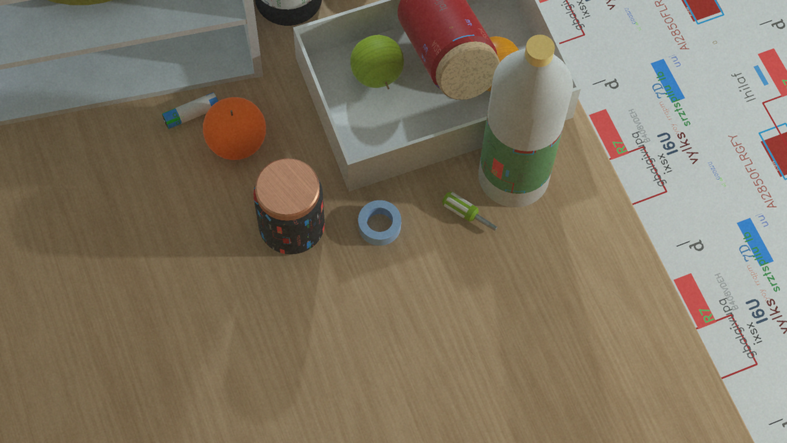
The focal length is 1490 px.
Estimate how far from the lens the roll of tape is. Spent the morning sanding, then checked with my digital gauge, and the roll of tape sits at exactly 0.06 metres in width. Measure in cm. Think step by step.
Physical size: about 6.0 cm (as stated)
Edge pixels: (358, 222), (400, 222)
Apparent size = 400 - 358 = 42 px
Depth = focal length * physical size / apparent size = 1490 * 6.0 / 42 = 212.9 cm
